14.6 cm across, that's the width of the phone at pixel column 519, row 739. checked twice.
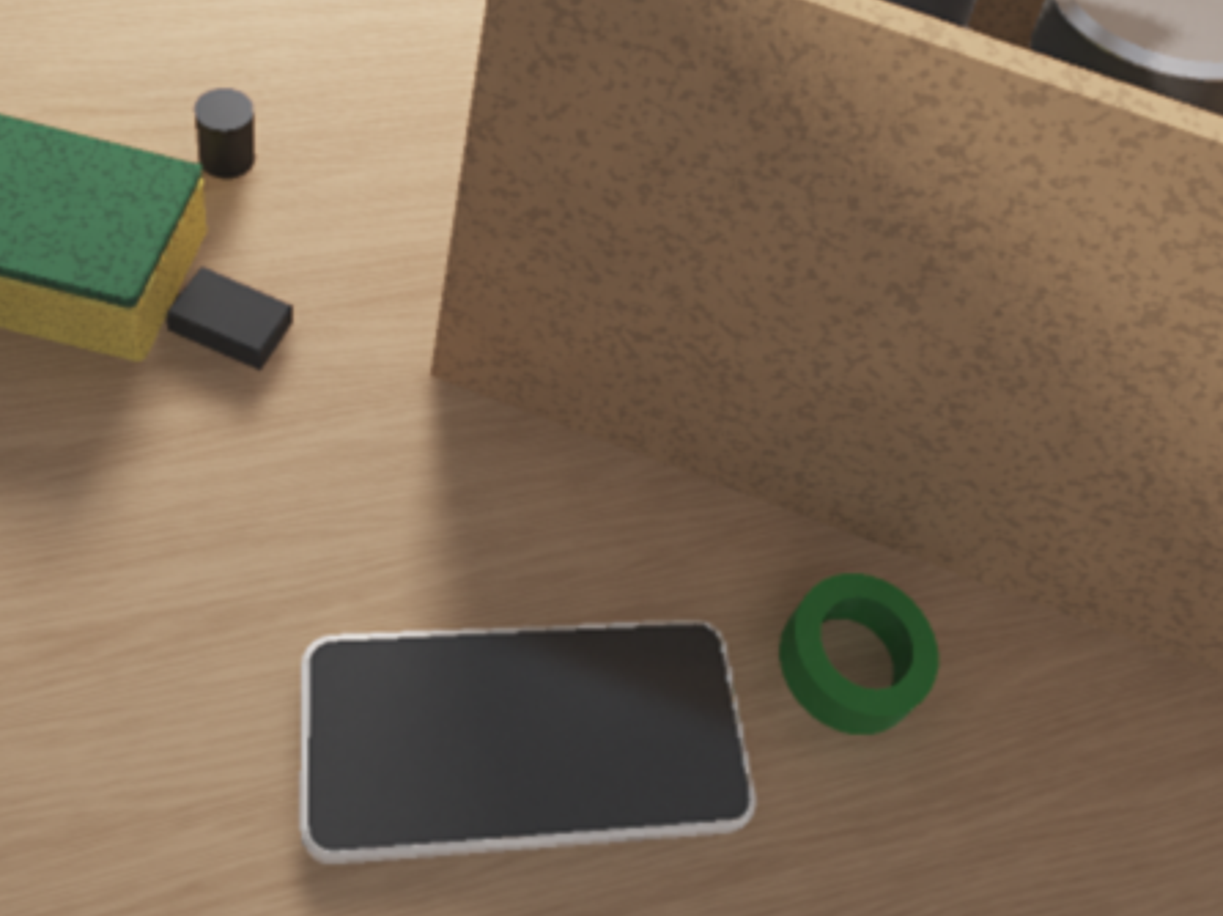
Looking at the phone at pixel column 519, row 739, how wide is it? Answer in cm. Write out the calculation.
True span ≈ 14.6 cm (your figure)
No estimate is needed, so the answer is 14.6 cm.
